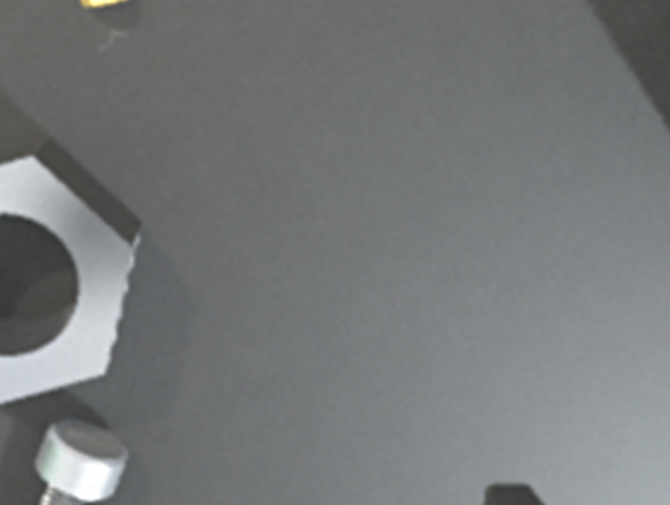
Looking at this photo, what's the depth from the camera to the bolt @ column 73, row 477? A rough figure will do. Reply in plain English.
0.2m or so.
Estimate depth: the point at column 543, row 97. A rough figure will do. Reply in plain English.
It's roughly 0.2m from the lens.
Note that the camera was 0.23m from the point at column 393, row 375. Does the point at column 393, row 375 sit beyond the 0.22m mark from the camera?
Yes.
